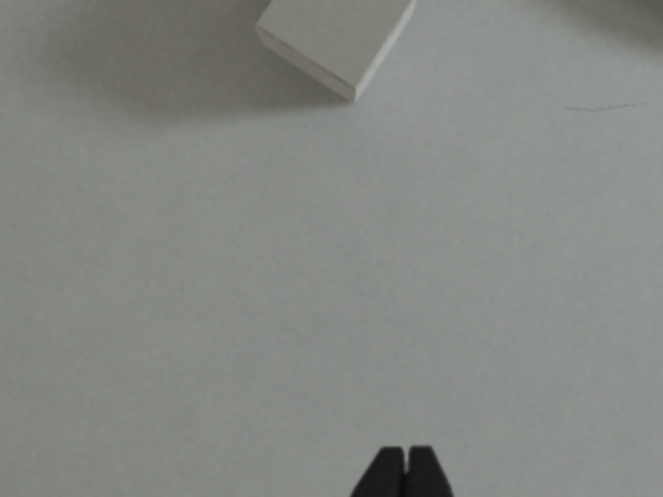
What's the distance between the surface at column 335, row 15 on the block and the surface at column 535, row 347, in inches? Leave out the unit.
4.6
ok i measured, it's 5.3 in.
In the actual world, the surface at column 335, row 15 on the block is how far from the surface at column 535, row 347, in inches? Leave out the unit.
5.3
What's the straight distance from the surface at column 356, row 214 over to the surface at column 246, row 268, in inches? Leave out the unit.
1.6
